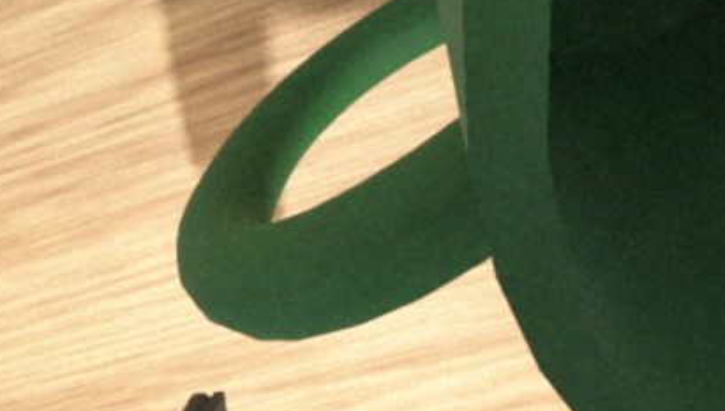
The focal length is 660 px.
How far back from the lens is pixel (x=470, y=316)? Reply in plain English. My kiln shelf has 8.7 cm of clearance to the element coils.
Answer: That's 16.5 cm.
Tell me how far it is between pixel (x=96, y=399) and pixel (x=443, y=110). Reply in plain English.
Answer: My estimate is 12.7 cm.
